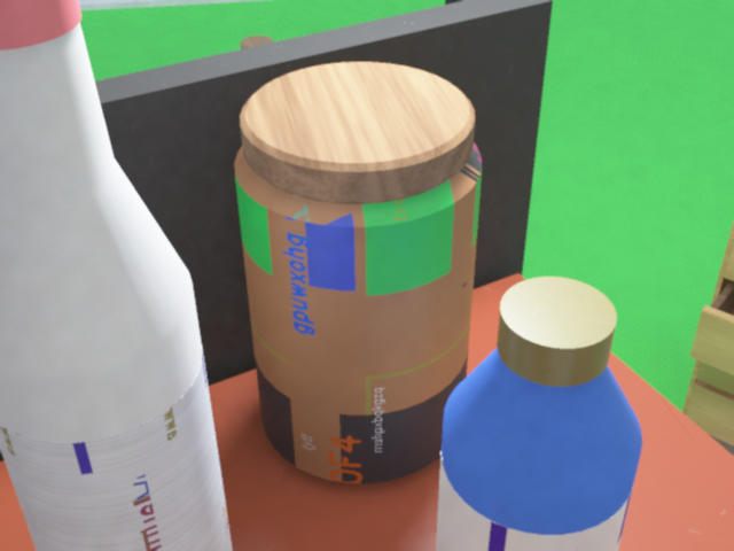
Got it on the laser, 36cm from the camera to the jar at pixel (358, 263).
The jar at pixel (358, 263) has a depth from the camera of 36cm.
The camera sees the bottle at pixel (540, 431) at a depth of 28.9cm.
